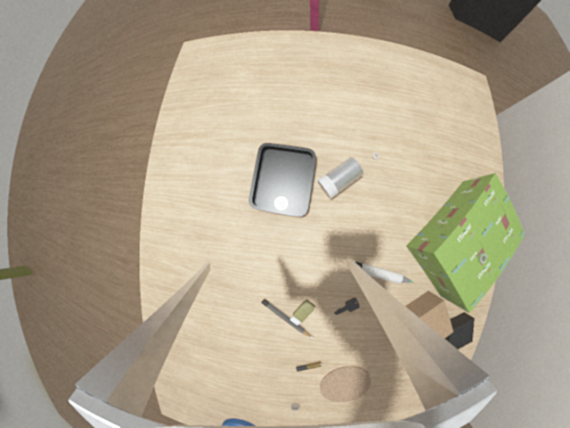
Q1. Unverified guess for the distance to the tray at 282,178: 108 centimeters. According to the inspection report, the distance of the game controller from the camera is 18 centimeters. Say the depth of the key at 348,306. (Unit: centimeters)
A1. 32 centimeters

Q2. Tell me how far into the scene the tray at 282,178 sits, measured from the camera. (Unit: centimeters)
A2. 33.5 centimeters

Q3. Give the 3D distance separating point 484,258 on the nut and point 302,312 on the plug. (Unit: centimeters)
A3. 28 centimeters

